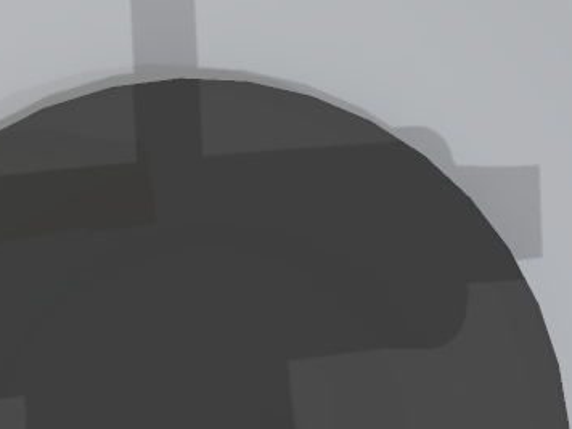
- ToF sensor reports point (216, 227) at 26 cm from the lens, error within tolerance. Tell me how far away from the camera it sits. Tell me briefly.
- The answer is 26 cm.
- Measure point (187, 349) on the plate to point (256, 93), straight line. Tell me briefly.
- Straight line: 7.2 cm.
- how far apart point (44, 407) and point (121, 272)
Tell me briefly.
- 4 cm
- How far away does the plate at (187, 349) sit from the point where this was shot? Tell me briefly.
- The camera is 25.9 cm from the plate at (187, 349).
